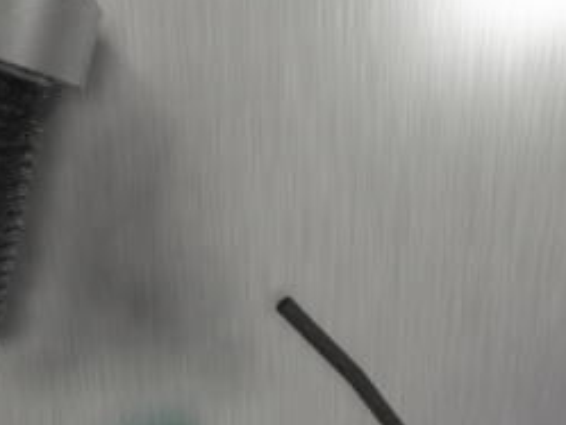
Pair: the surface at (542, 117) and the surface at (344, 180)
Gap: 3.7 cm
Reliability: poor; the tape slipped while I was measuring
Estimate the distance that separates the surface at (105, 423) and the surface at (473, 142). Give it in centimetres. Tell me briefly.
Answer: ~11cm
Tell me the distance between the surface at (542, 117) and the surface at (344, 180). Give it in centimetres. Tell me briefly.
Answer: Somewhere around 4.5cm.
